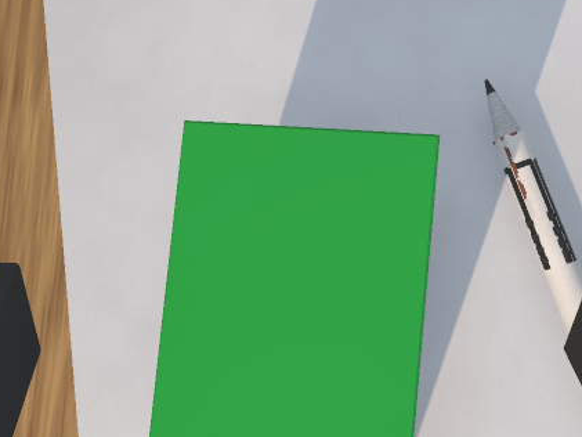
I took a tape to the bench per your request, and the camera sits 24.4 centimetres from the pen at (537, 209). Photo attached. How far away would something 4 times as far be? 97.6 centimetres
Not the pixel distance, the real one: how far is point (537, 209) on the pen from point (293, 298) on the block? 11.5 centimetres
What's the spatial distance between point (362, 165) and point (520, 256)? 11.1 centimetres
